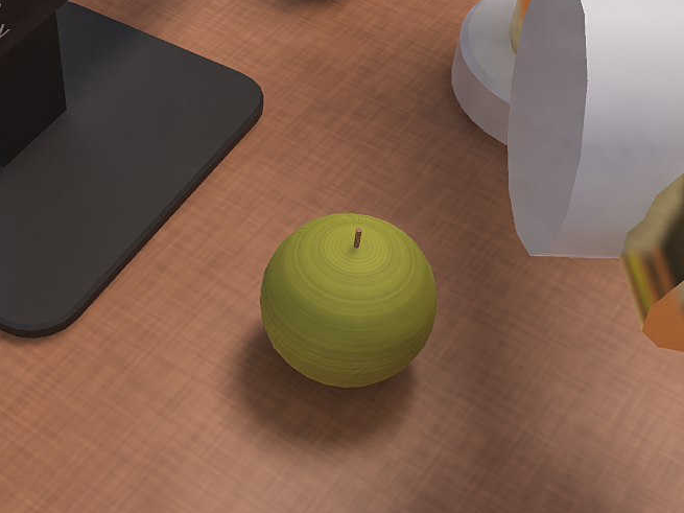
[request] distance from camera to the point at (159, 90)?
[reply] Approx. 65.8 centimetres.
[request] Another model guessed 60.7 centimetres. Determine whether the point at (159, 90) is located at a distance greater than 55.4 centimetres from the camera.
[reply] Yes.
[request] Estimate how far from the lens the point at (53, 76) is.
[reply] Approx. 61.5 centimetres.
